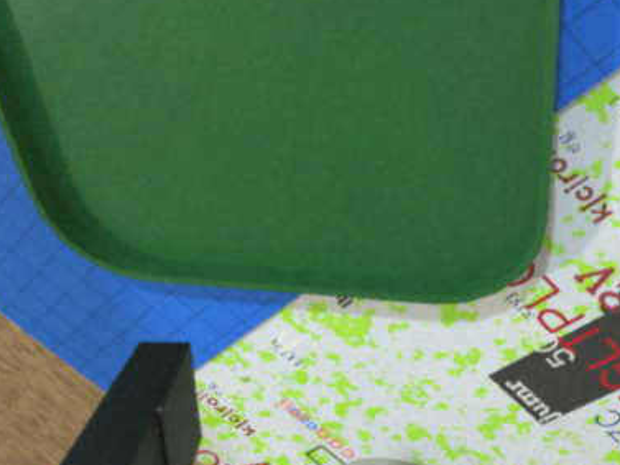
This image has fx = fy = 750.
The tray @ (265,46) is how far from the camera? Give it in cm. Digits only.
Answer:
21.6
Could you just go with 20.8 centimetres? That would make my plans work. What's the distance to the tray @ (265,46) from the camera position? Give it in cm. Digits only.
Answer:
21.6
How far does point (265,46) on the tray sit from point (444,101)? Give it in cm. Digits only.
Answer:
5.3
